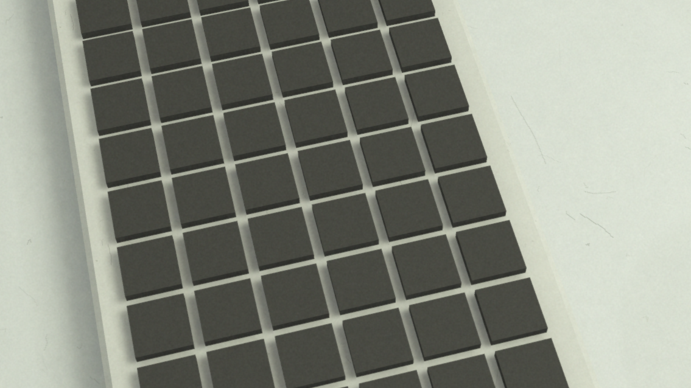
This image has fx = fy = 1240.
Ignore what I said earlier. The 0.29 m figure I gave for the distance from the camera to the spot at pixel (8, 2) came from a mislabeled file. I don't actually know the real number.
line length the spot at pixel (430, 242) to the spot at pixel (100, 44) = 0.12 m
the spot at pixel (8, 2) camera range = 0.42 m
